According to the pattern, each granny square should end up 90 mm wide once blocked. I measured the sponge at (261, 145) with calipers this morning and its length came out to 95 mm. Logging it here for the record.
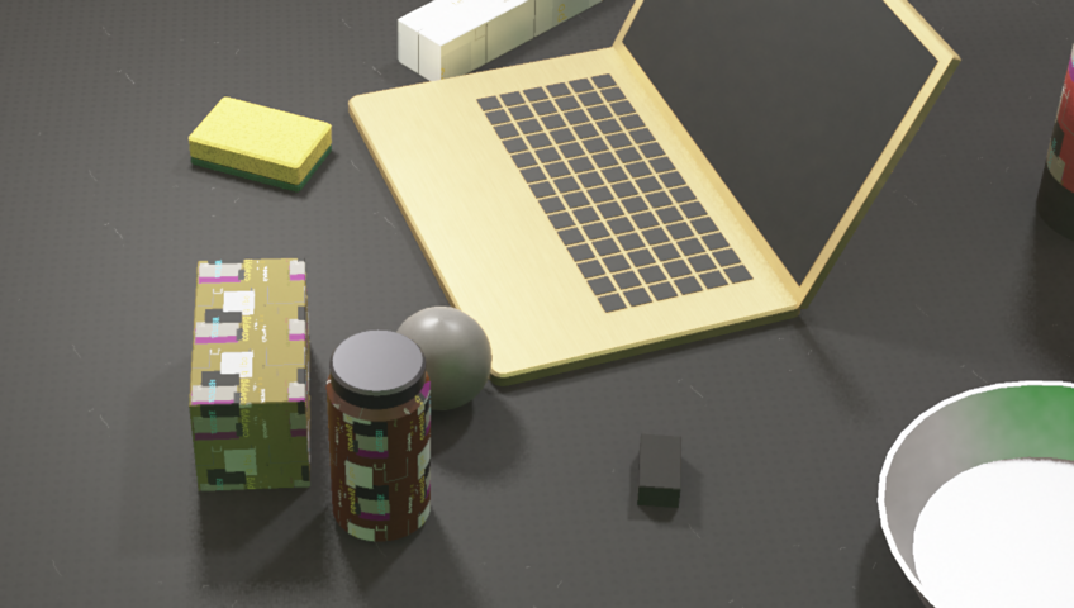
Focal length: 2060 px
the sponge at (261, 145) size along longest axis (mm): 95
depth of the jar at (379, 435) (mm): 1179
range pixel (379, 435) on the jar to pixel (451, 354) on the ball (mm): 125
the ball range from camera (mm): 1290
